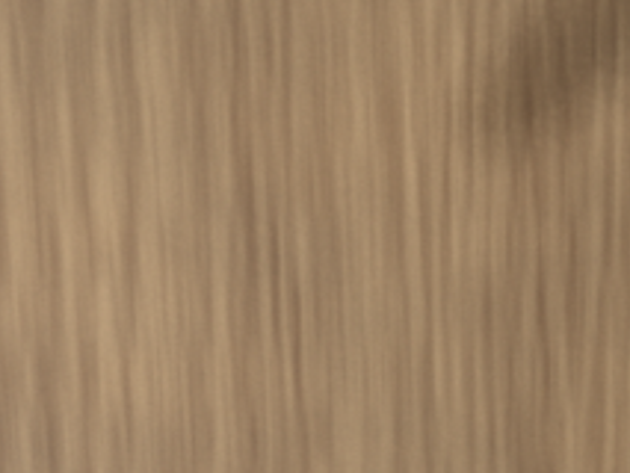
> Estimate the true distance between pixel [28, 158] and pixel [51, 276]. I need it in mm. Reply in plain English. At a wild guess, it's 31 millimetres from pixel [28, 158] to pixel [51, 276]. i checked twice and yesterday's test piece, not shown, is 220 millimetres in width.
Close to 22 millimetres.
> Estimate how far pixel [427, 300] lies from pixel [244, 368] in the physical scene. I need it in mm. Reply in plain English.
My estimate is 37 millimetres.
